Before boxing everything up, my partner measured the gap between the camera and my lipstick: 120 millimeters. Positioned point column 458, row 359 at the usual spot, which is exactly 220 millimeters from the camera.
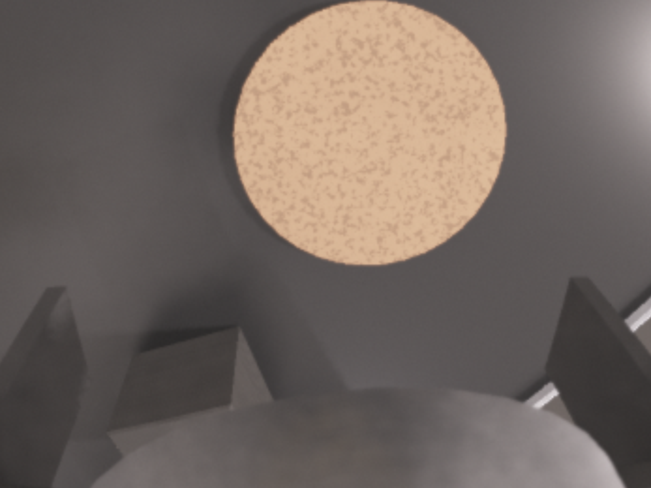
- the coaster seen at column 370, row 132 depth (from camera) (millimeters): 174
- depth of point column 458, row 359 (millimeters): 220
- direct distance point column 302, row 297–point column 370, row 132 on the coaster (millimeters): 65
